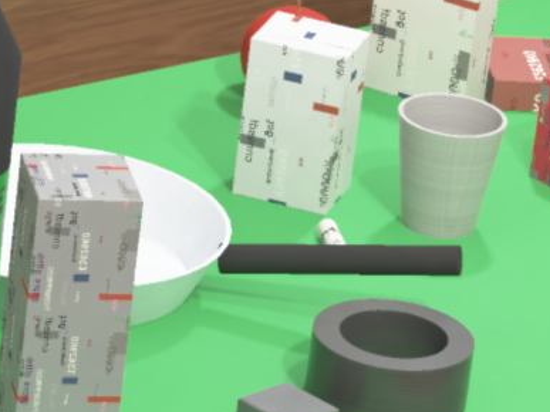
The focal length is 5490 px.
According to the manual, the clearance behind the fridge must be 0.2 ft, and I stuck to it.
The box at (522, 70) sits 14 ft from the camera.
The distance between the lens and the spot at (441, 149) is 13 ft.
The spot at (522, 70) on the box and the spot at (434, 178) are 1 ft apart.
